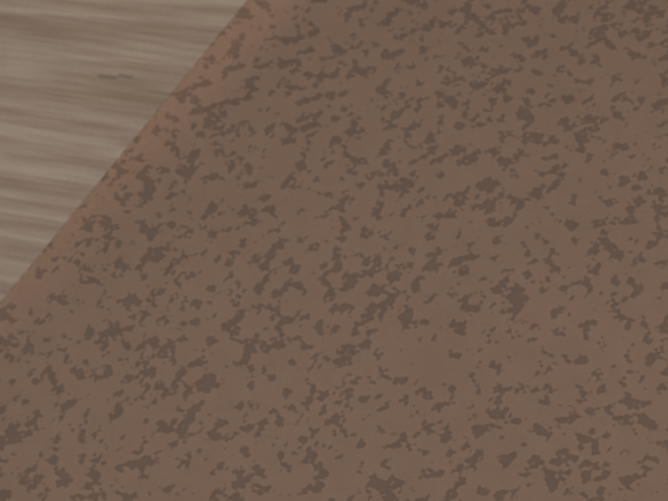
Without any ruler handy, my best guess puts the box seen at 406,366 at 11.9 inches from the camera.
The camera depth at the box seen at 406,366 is 9.8 inches.
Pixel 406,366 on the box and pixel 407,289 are 0.5 inches apart.
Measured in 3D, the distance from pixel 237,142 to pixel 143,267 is 1 inch.
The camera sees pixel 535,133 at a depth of 10.6 inches.
